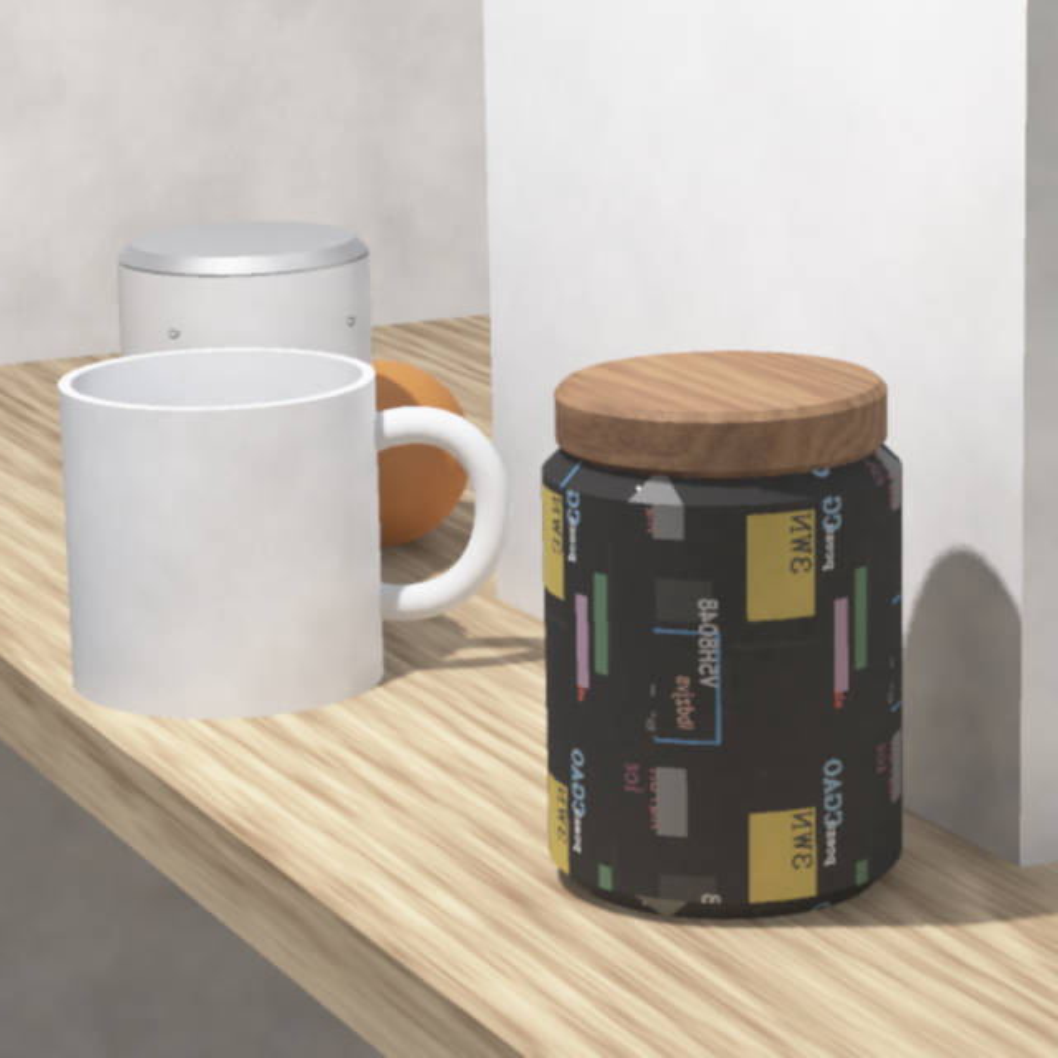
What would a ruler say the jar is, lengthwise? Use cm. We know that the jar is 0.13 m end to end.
13 cm end to end.
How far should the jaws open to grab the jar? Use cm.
7.9 cm wide.
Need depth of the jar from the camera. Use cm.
89.7 cm from the camera.
